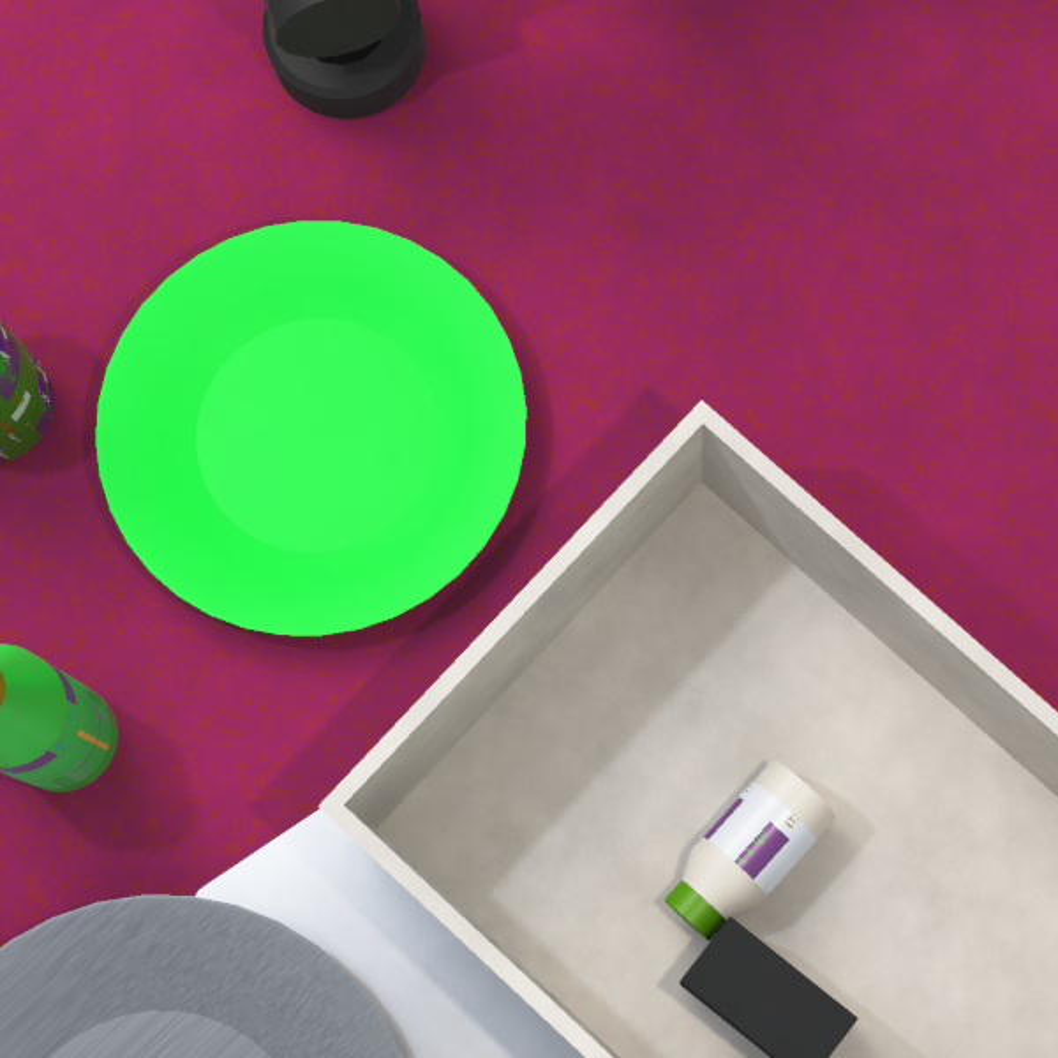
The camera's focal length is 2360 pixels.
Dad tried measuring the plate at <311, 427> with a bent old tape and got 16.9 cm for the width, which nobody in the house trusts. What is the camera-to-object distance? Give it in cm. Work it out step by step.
Actual size ≈ 22.0 cm
Opposite edges: (97, 427), (524, 427)
Apparent size = 524 − 97 = 427 px
Distance = focal length × actual size / apparent size = 2360 × 22.0 / 427 = 121.6 cm
